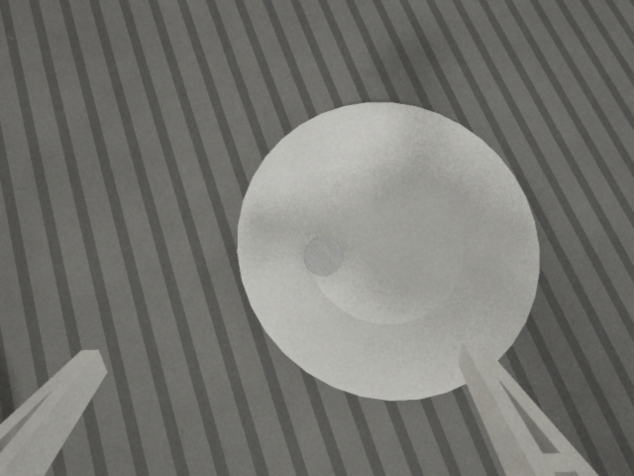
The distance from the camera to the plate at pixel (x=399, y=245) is 196 mm.
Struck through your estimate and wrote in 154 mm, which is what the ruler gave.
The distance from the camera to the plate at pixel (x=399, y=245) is 154 mm.
